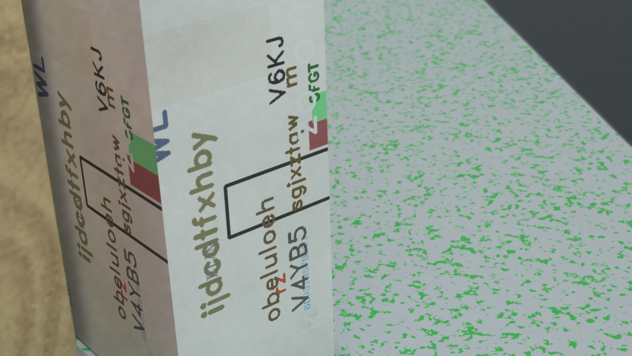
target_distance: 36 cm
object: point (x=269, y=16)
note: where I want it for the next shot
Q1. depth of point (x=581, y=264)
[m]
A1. The depth is 0.45m.

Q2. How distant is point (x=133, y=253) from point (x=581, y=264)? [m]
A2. ~0.209m

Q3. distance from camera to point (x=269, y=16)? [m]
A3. Roughly 0.317m.

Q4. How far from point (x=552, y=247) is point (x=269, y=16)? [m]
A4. Roughly 0.208m.

